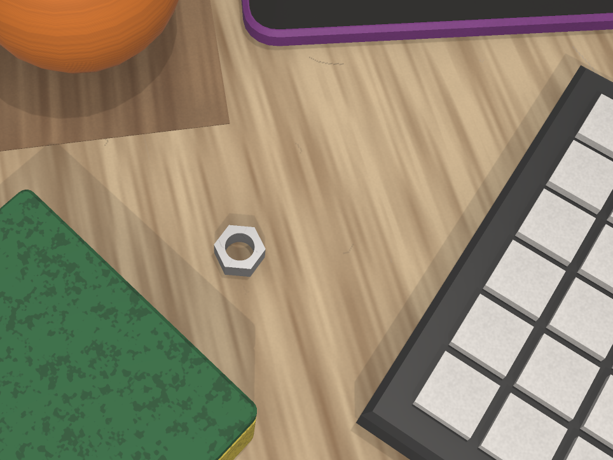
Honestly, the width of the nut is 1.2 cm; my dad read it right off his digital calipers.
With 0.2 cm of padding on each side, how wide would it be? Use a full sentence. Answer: It works out to 1.6 cm.
